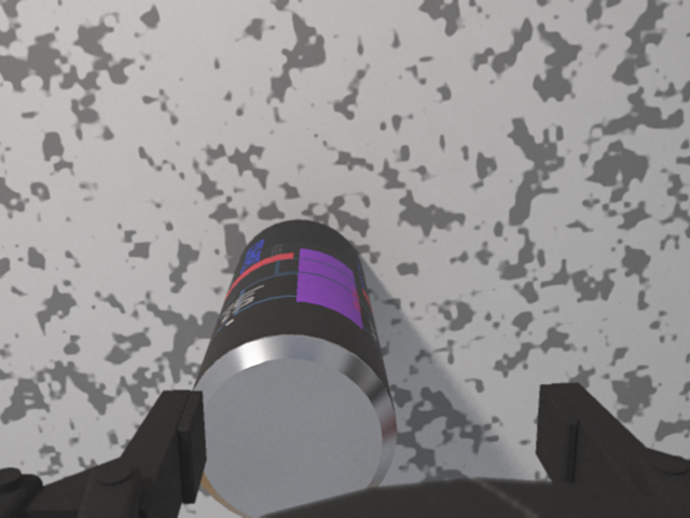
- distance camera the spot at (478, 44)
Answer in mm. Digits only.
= 284
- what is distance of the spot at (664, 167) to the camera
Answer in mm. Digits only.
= 300
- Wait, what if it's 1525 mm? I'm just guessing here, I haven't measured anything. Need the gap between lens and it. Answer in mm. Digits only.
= 300
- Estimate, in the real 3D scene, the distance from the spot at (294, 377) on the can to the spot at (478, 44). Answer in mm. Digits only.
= 168
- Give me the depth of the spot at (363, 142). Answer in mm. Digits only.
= 292
